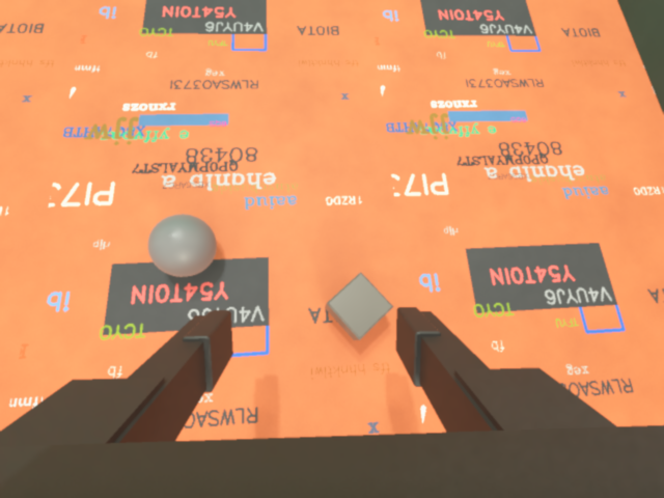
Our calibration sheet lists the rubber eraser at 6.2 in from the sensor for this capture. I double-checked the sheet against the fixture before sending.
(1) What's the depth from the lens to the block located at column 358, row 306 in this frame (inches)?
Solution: 7.6
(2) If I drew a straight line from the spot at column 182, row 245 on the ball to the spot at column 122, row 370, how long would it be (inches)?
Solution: 3.6
